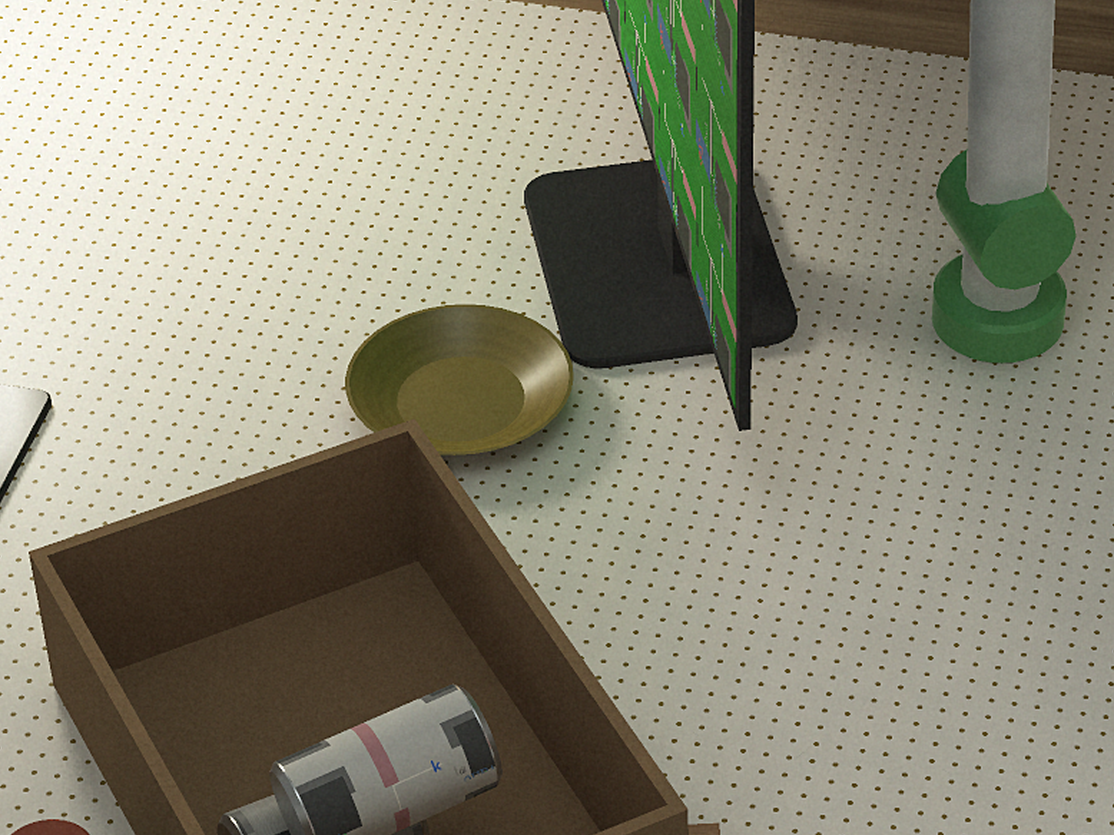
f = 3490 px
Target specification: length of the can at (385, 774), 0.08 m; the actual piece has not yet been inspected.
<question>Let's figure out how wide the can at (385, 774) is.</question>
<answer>The width of the can at (385, 774) is 0.06 m.</answer>
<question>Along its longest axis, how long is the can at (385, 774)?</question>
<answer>Along its longest axis, the can at (385, 774) measures 0.13 m.</answer>
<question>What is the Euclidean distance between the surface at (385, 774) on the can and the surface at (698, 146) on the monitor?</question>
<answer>Straight-line distance, the surface at (385, 774) on the can to the surface at (698, 146) on the monitor: 0.5 m.</answer>
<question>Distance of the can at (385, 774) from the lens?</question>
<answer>The camera is separated from the can at (385, 774) by 2.01 m.</answer>
